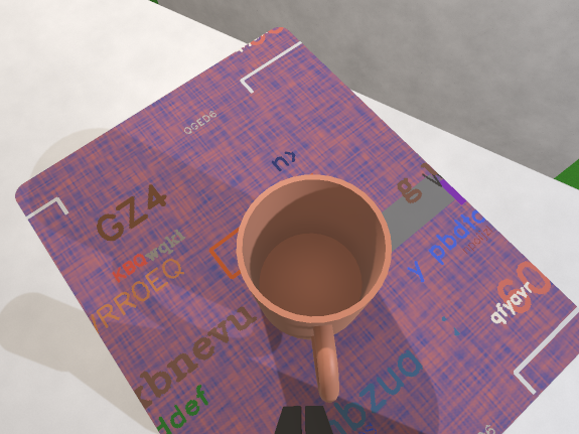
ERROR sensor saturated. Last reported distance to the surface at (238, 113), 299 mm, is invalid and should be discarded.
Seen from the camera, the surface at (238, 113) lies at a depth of 343 mm.
